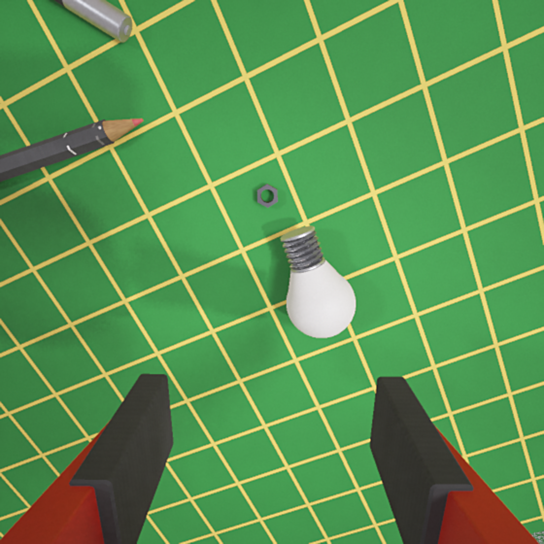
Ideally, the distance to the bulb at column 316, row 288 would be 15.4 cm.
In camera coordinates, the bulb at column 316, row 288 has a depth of 15.1 cm.
